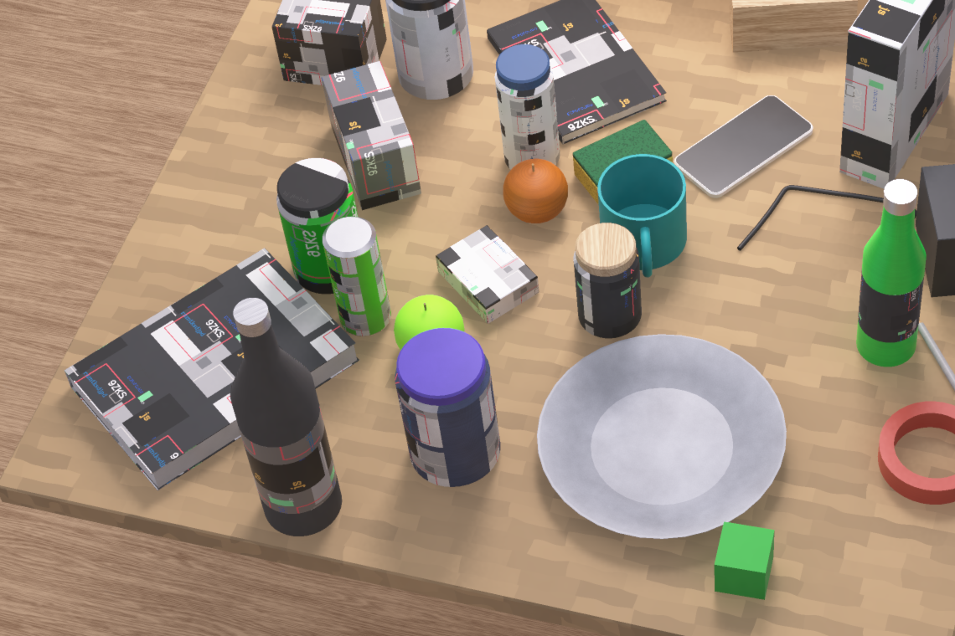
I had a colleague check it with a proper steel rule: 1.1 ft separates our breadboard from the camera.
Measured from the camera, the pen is 7 ft away.
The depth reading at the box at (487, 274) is 7 ft.
